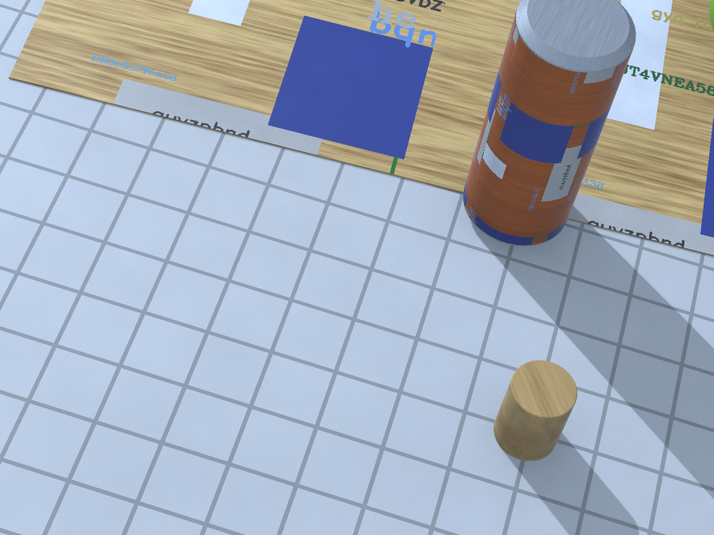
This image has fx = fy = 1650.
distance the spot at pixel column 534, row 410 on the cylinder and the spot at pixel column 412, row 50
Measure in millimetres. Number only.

246

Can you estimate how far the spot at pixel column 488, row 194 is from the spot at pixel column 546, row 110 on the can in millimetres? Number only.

72

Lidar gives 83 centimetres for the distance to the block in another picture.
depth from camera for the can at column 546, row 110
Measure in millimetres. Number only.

717

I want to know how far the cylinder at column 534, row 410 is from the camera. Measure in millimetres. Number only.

703

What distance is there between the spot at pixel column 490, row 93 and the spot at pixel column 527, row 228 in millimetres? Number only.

103

